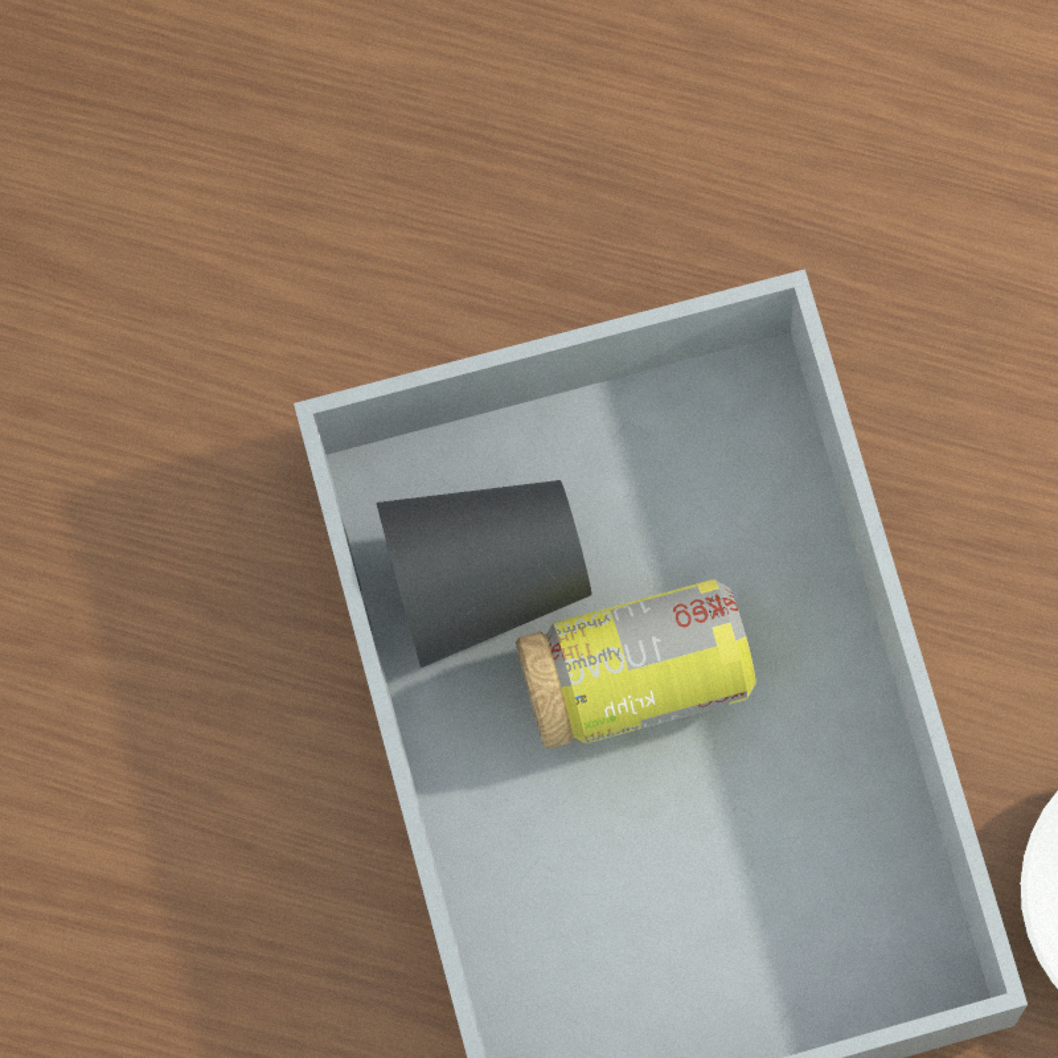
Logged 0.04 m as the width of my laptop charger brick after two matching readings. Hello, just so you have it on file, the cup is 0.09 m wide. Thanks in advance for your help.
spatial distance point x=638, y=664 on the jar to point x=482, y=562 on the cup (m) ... 0.09
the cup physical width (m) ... 0.09
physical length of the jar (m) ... 0.11
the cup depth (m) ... 1.86
